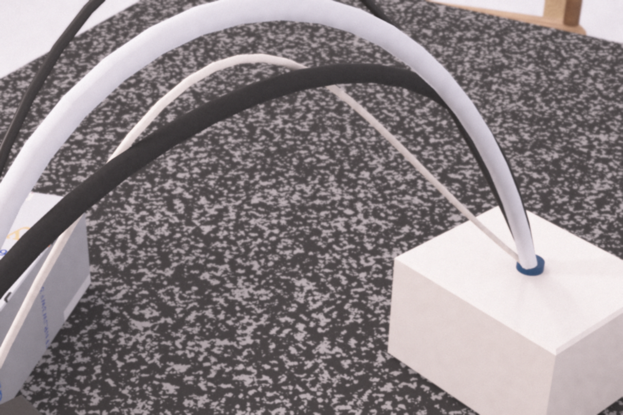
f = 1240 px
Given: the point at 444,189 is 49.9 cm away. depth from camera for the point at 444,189 49.9 cm
